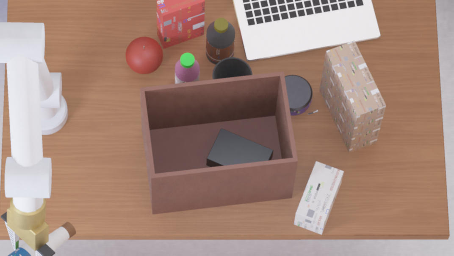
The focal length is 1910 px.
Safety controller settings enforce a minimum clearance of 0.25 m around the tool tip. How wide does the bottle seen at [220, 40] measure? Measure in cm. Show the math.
Distance from the camera ≈ 410.8 cm
Opposite edges: (206, 41), (234, 41)
Span in pixels = 234 - 206 = 28 px
True span = distance from the camera × span in pixels / focal length = 410.8 × 28 / 1910 = 6.0 cm
